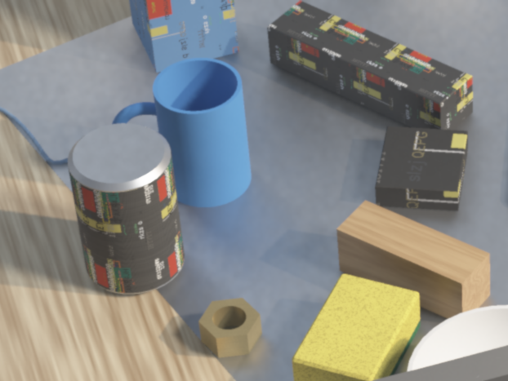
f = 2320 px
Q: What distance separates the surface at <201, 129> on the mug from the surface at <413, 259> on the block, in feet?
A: 0.6
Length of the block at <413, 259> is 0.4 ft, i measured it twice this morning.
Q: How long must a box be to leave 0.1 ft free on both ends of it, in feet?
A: 0.6
